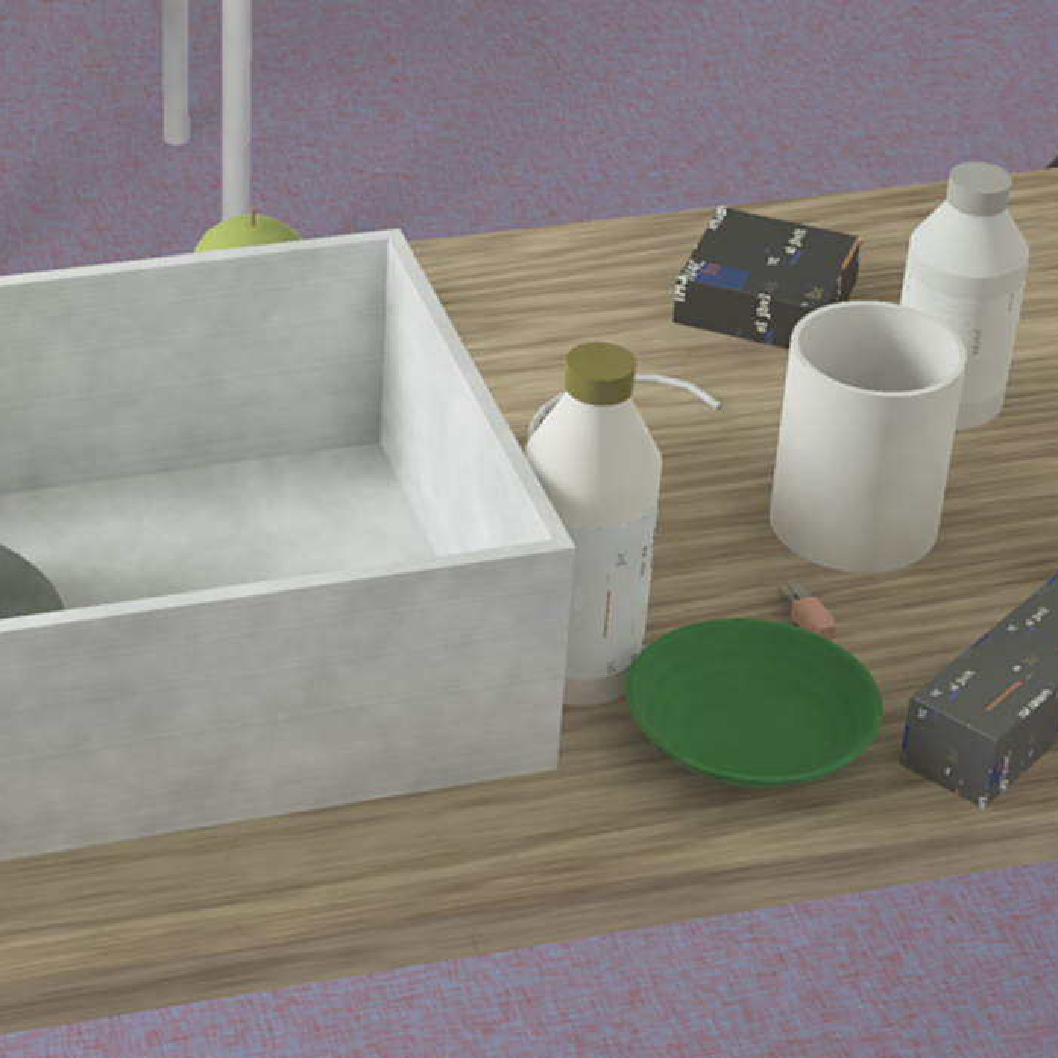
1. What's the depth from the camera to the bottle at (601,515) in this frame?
1.39 metres, roughly.
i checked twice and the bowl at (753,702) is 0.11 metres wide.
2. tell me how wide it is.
0.11 metres
